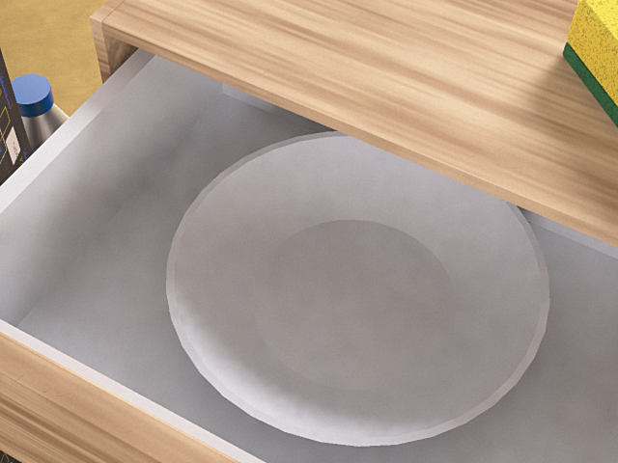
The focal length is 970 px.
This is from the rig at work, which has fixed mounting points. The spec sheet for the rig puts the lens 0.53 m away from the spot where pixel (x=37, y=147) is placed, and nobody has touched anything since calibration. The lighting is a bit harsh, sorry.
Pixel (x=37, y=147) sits 0.53 m from the camera.
